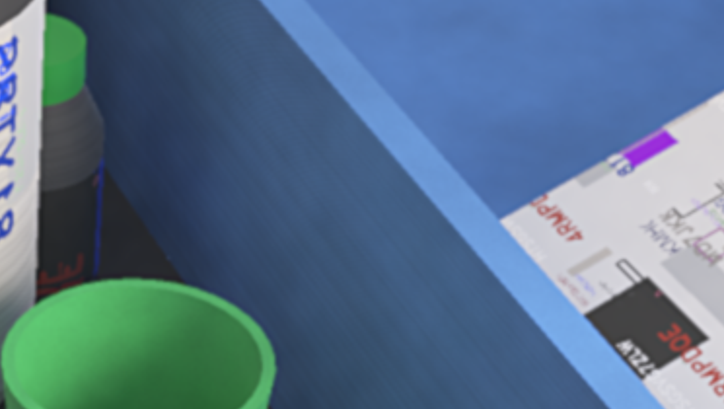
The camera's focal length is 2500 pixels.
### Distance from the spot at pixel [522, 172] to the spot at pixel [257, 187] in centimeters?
15.7 cm

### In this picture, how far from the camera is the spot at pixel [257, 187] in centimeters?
71.1 cm

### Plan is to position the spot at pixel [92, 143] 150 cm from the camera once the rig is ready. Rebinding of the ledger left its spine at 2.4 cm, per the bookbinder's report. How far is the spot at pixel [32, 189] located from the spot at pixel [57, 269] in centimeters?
9.7 cm

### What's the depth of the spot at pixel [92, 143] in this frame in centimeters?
71.9 cm

